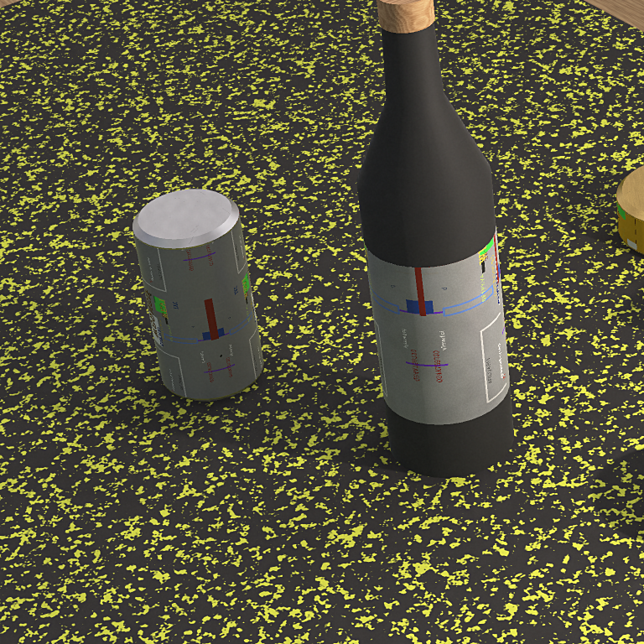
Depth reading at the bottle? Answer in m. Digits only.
1.24
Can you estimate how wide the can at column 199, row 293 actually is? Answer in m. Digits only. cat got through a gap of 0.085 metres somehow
0.07
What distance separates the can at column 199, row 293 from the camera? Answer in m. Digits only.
1.36
